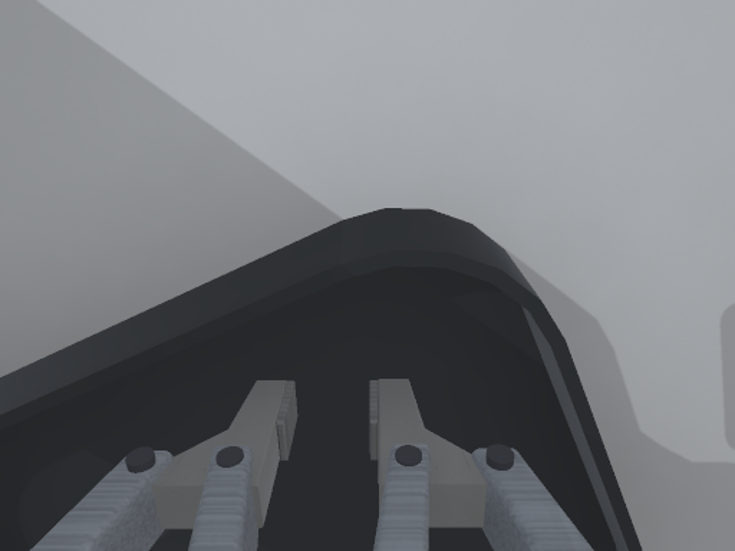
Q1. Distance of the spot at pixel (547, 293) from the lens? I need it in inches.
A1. 5.2

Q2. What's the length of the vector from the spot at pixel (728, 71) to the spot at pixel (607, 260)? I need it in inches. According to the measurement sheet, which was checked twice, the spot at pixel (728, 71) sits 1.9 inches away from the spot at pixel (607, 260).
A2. 1.9

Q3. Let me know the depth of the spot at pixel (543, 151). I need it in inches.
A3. 4.7

